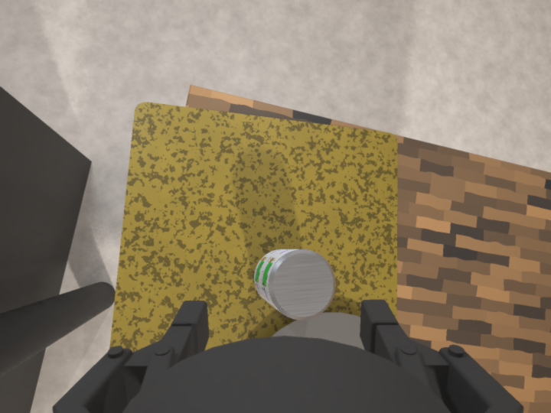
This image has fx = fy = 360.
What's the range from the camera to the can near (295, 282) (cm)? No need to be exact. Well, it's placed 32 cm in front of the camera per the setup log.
32
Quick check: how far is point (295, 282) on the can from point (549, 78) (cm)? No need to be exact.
160
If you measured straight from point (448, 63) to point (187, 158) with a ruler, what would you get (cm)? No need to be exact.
125
